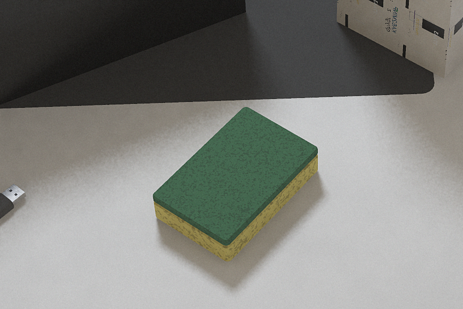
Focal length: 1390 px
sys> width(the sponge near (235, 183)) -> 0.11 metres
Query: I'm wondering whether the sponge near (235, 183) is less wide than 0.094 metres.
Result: No
